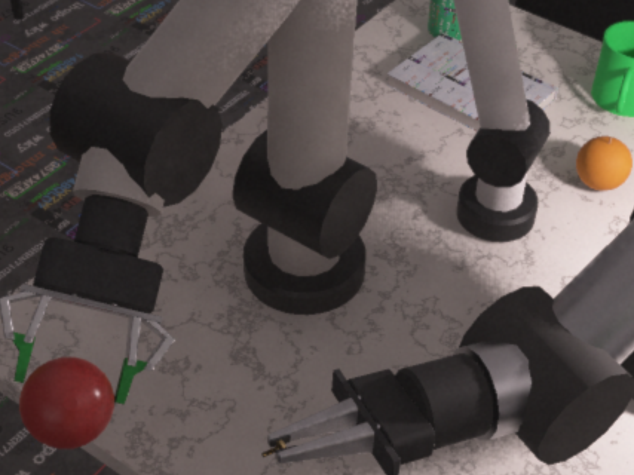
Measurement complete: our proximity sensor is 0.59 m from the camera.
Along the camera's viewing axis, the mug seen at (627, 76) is 1.38 m out.
